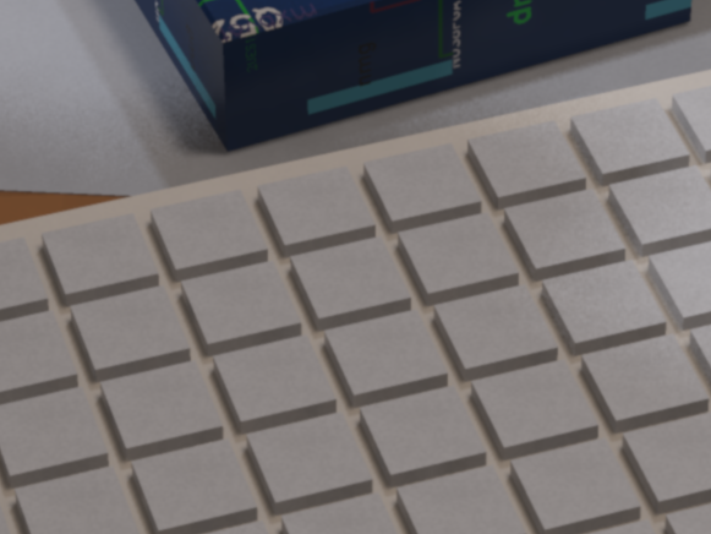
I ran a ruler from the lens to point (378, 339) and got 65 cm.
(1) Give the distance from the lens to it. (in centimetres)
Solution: It's 65 cm away.
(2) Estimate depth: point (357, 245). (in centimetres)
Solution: The depth is 66.7 cm.
